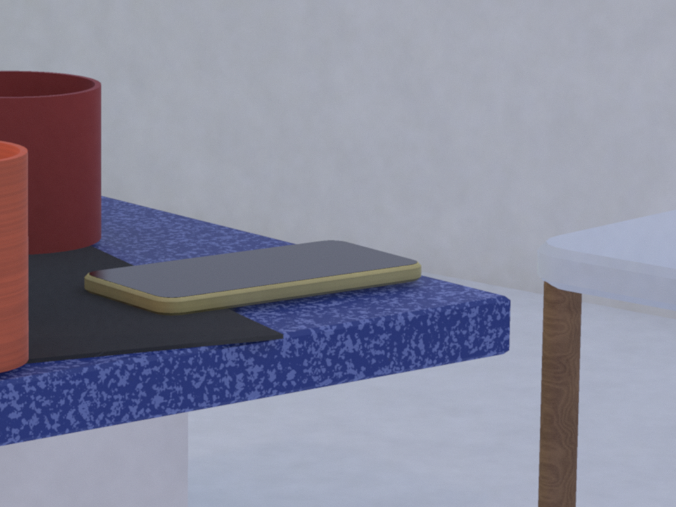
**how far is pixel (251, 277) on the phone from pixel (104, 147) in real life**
approx. 348 cm

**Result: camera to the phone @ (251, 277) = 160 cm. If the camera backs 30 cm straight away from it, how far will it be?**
190 cm

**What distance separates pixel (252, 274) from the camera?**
approx. 161 cm

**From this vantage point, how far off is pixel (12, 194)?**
approx. 143 cm

